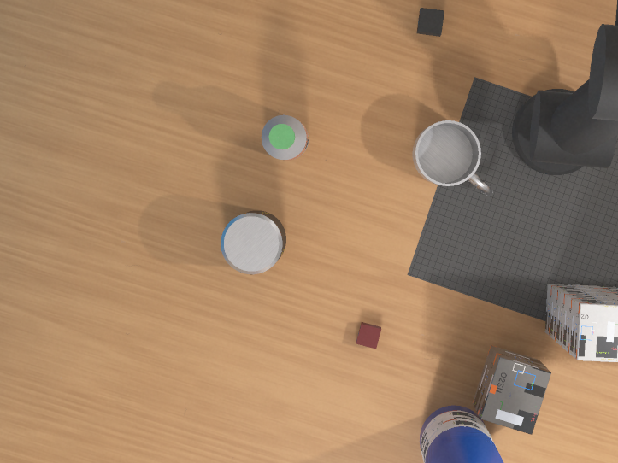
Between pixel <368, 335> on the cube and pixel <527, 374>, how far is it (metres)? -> 0.21 meters
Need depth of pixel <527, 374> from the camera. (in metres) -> 1.78 meters
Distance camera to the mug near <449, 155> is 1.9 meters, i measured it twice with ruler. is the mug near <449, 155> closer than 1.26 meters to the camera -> no
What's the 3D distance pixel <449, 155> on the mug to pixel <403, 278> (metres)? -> 0.17 meters
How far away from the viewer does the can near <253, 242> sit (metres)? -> 1.81 meters
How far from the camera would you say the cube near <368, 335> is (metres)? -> 1.89 meters
